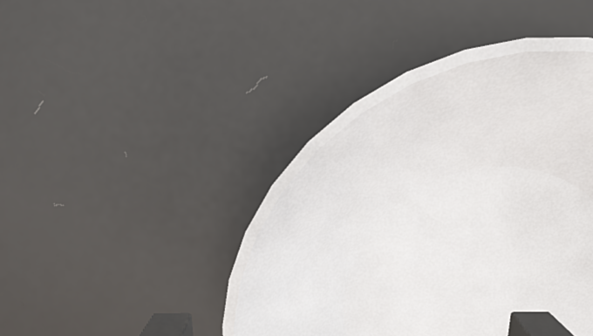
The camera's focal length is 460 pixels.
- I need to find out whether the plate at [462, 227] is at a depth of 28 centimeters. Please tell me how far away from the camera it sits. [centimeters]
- 14 centimeters
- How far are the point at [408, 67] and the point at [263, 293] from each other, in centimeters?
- 7.6 centimeters
